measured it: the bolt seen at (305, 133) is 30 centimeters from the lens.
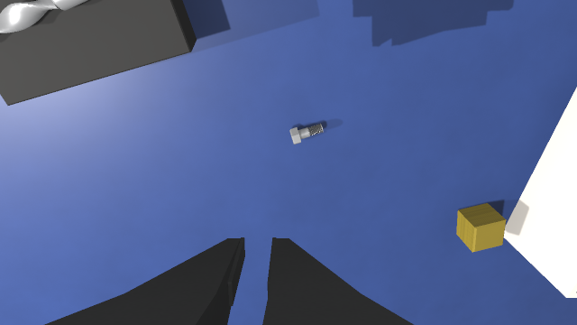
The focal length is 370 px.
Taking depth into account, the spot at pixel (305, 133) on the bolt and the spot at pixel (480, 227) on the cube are 20 centimeters apart.
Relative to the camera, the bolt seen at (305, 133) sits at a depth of 30 centimeters.
